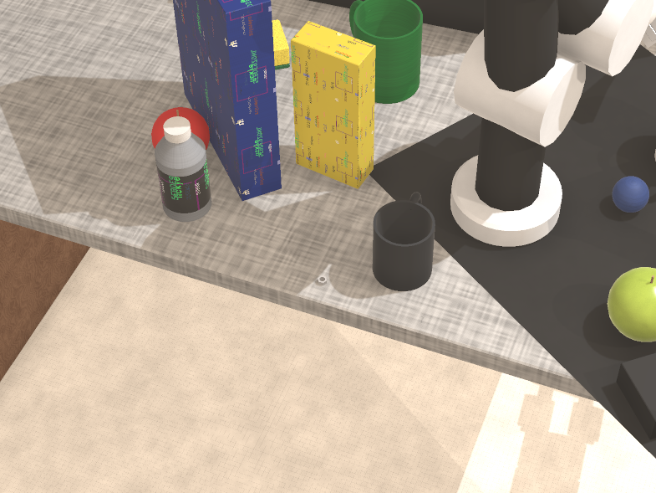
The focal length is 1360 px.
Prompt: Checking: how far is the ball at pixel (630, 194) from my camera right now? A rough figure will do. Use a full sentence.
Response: The depth of the ball at pixel (630, 194) is 5 ft.

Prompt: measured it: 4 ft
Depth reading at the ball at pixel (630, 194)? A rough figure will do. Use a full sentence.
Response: The camera sees the ball at pixel (630, 194) at a depth of 4 ft.

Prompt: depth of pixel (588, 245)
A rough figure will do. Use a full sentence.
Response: Relative to the camera, pixel (588, 245) sits at a depth of 4 ft.

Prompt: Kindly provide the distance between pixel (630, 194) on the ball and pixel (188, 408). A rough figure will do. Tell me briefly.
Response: Straight-line distance, pixel (630, 194) on the ball to pixel (188, 408): 3 ft.

